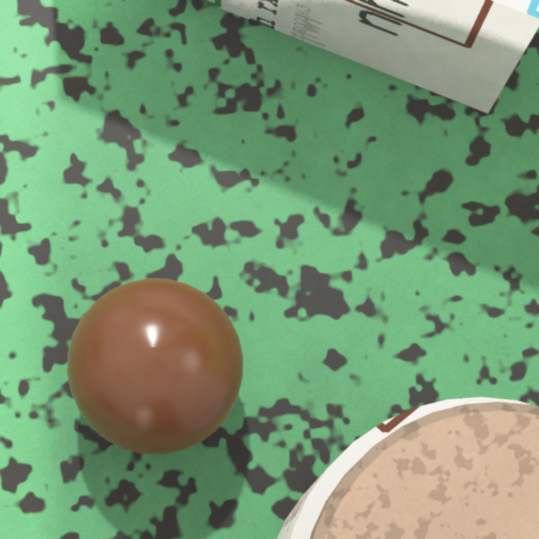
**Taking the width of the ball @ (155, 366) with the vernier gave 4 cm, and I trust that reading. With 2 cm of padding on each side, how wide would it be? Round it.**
It works out to 8 cm.

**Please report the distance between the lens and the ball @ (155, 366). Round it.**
36 cm.

